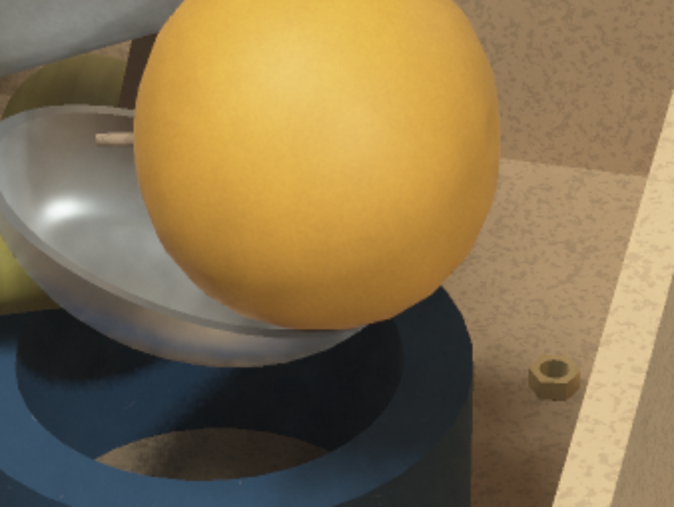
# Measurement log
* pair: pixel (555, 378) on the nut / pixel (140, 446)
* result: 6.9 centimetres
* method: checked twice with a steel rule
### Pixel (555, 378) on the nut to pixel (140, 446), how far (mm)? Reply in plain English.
The Euclidean distance from pixel (555, 378) on the nut to pixel (140, 446) measures 69 millimetres.

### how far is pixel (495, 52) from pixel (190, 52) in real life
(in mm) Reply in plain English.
Between pixel (190, 52) and pixel (495, 52), the distance is 164 millimetres.

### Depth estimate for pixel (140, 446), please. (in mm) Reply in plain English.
Measured from the camera, pixel (140, 446) is 574 millimetres away.

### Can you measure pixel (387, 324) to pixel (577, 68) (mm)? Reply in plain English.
The direct distance between pixel (387, 324) and pixel (577, 68) works out to 100 millimetres.

